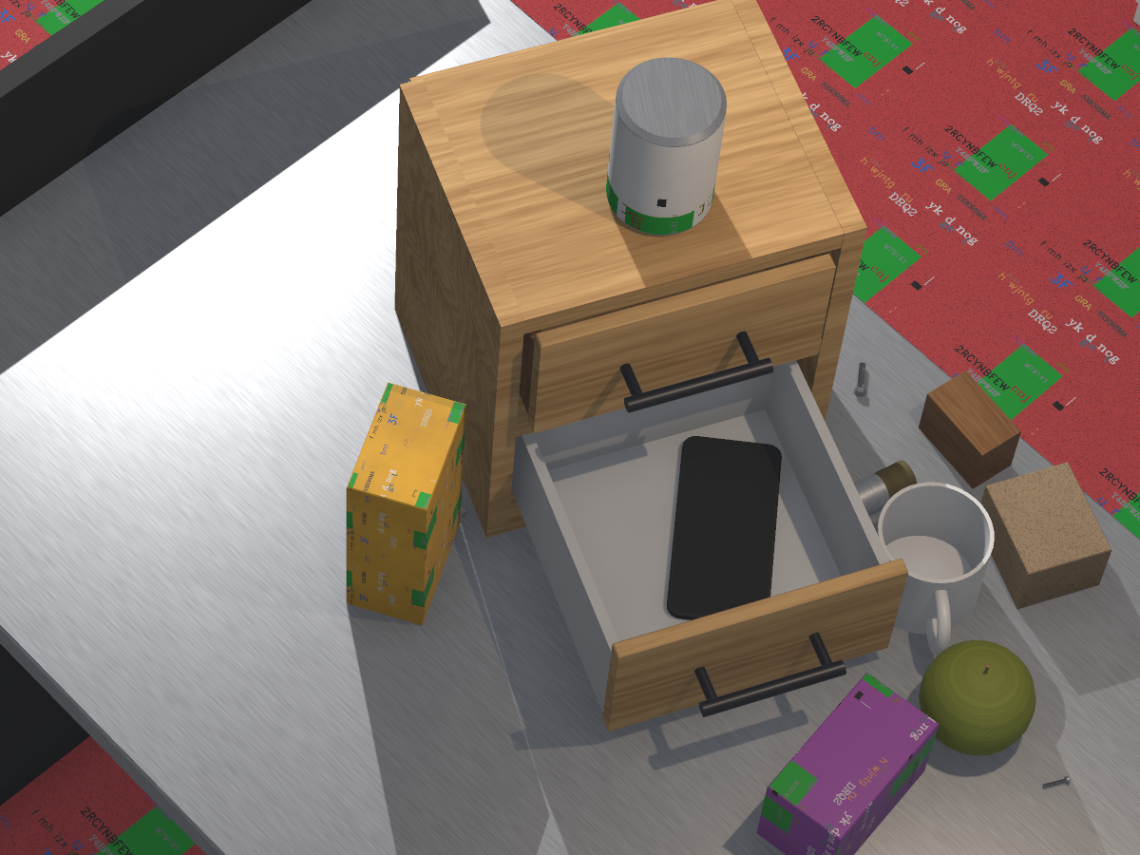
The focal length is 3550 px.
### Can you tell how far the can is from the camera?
Approx. 2.34 metres

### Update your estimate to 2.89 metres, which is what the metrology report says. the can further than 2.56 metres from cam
Yes

